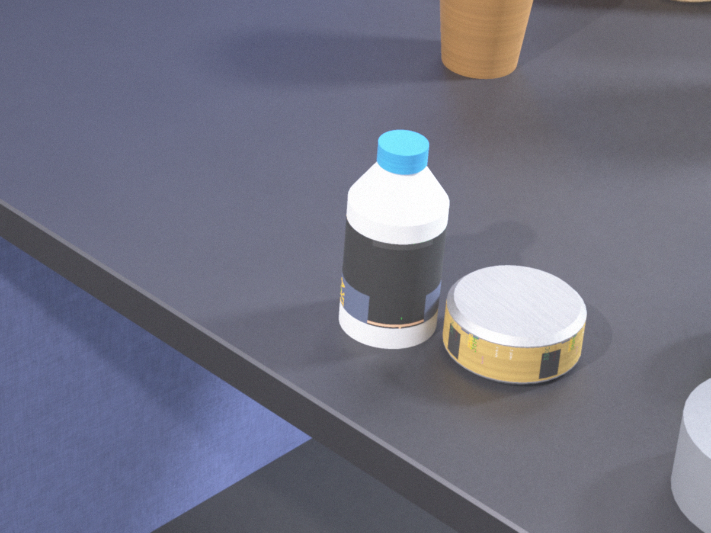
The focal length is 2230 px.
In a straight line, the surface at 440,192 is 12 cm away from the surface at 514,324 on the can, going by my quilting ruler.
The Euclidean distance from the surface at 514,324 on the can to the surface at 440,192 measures 12 cm.
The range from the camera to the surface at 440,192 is 177 cm.
